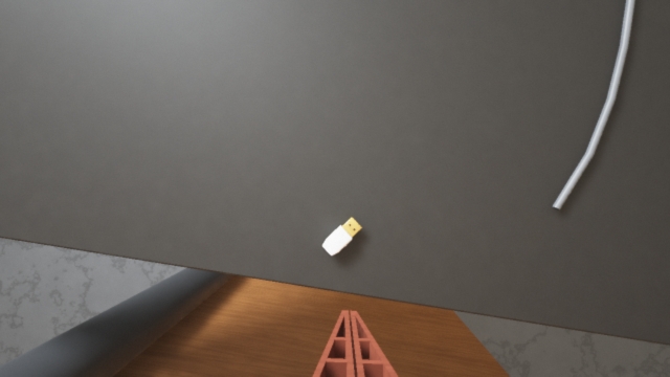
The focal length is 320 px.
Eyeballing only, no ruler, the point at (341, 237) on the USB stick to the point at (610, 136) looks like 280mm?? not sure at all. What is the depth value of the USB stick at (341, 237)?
The depth is 265mm.

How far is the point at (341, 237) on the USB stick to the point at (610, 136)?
They're about 242mm apart.

